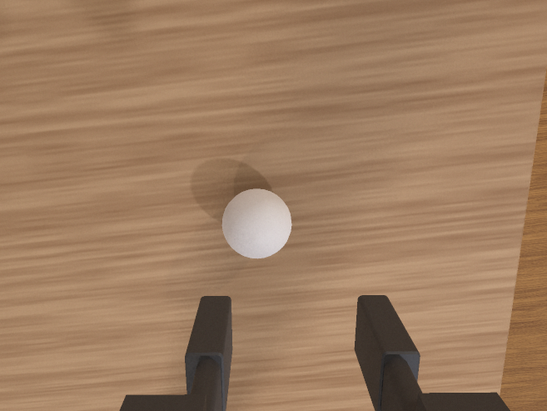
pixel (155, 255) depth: 284 millimetres.
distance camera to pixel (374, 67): 237 millimetres.
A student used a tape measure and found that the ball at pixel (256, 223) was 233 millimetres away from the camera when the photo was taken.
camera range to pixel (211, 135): 251 millimetres.
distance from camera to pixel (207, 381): 102 millimetres.
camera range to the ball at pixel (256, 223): 233 millimetres.
